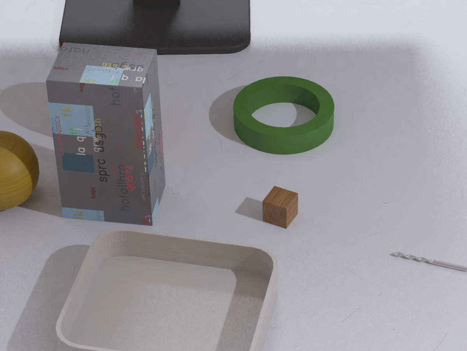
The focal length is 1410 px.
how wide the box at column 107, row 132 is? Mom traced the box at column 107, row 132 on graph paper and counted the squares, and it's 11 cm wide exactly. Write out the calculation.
Real size ≈ 11.0 cm (from the question)
Answer: 11.0 cm
